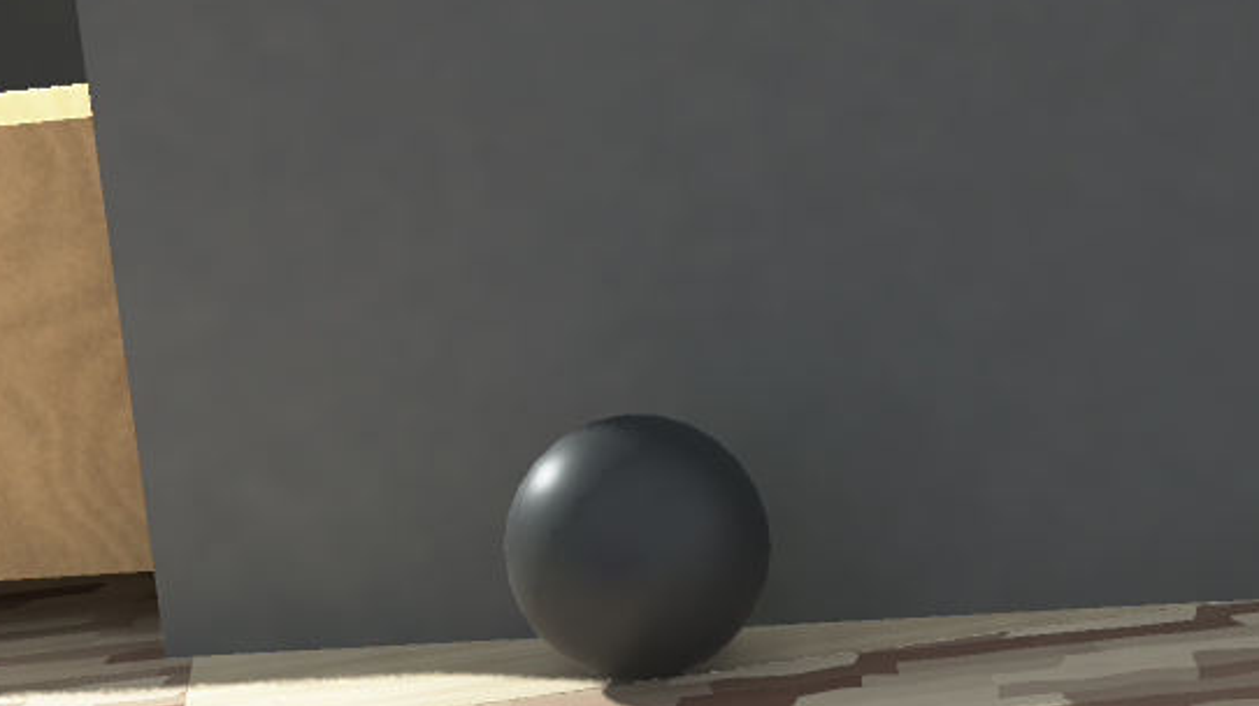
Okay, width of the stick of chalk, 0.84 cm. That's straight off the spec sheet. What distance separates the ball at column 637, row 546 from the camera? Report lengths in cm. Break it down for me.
Physical size ≈ 5.6 cm
Edges: (543, 640), (730, 453)
Size in the image = √((730 - 543)² + (640 - 453)²) = 264 px
Focal length ≈ 3960 px
Depth = focal length · physical size / size in the image = 3960 · 5.6 / 264 = 84.0 cm
